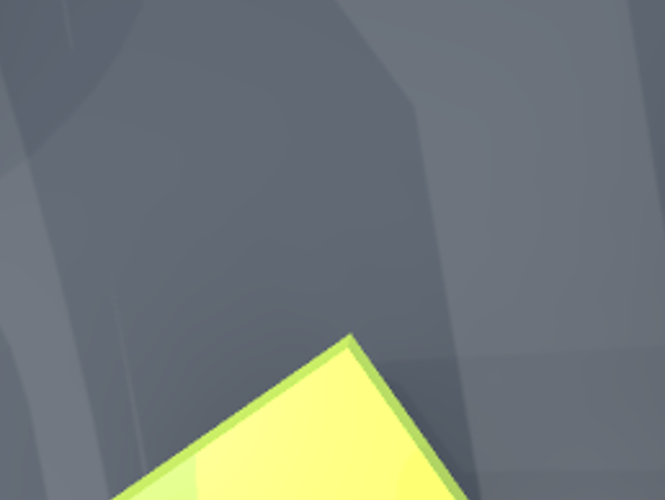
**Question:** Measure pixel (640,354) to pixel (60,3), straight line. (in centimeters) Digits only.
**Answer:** 9.4

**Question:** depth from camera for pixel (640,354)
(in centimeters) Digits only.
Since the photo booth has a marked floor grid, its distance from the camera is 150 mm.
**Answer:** 15

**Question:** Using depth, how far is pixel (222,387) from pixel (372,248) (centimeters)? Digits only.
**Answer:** 2.8

